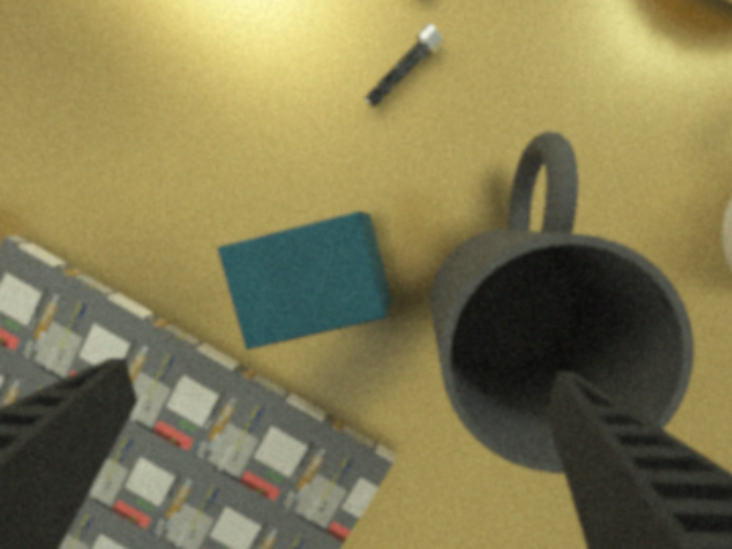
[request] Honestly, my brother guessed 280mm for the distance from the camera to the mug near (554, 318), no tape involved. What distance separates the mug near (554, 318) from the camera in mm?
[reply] 230mm.
